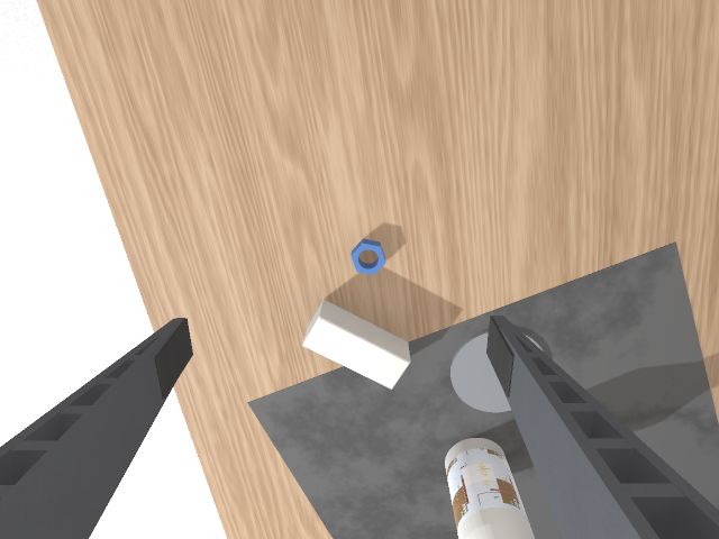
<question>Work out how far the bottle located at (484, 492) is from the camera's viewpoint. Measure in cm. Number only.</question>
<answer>40</answer>
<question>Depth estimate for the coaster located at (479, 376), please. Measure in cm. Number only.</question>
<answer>43.4</answer>
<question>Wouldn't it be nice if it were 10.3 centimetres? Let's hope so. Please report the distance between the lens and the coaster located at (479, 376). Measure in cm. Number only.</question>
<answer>43.4</answer>
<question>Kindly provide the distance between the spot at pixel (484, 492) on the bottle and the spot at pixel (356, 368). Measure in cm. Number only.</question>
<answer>15.3</answer>
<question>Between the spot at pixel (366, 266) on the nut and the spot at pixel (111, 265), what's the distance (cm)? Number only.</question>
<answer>93.5</answer>
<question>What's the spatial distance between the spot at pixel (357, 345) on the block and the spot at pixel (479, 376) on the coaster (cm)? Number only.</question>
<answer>12.6</answer>
